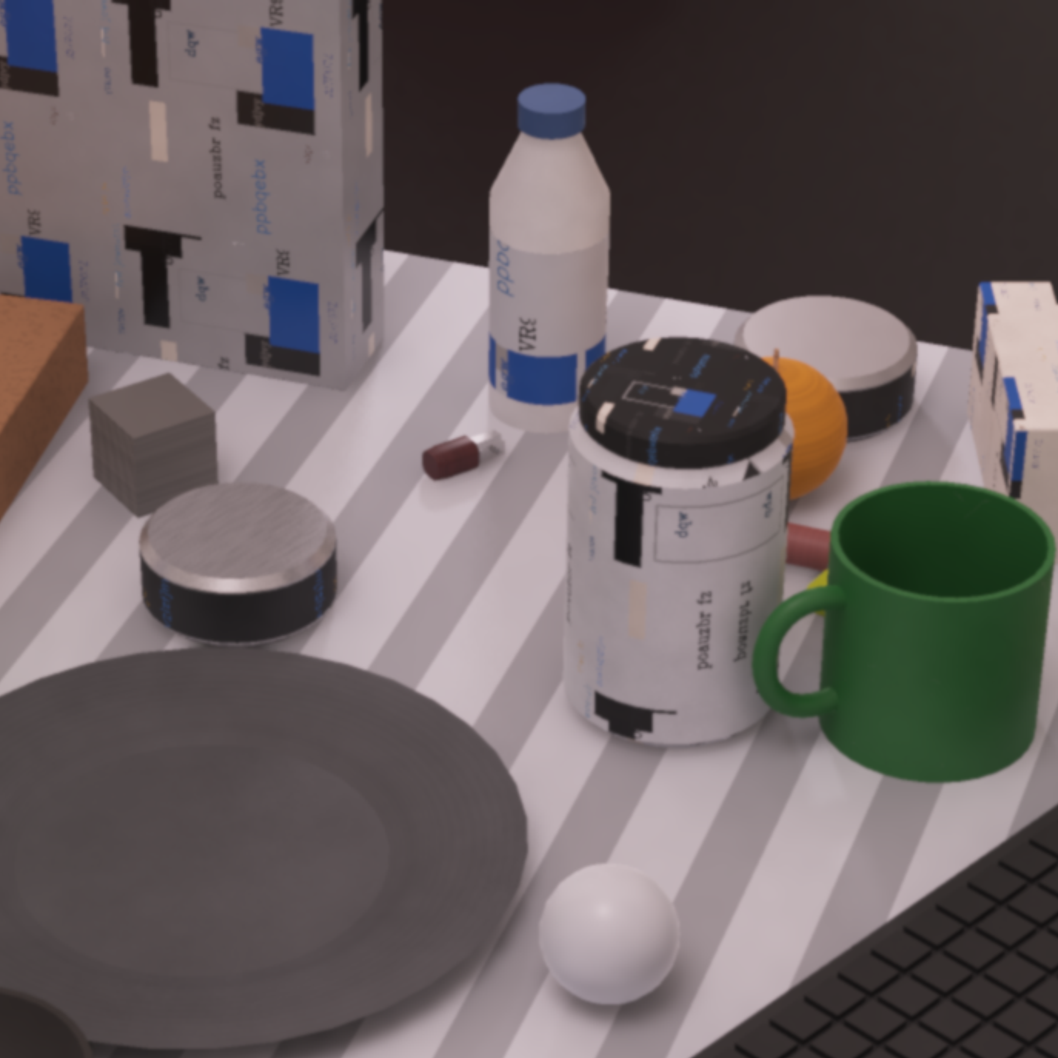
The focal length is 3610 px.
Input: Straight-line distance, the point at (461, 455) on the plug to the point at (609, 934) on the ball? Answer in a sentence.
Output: Taking depth into account, the point at (461, 455) on the plug and the point at (609, 934) on the ball are 0.38 m apart.
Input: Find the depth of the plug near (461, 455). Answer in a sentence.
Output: The z-distance from the camera to the plug near (461, 455) is 1.64 m.
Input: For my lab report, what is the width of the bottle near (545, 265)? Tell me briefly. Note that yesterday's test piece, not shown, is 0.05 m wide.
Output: The bottle near (545, 265) measures 0.05 m across.
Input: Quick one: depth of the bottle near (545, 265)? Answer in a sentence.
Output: Relative to the camera, the bottle near (545, 265) sits at a depth of 1.63 m.
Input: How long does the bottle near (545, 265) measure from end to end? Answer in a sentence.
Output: The longest visible dimension of the bottle near (545, 265) is 0.16 m.
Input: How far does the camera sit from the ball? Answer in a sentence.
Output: Relative to the camera, the ball sits at a depth of 1.31 m.
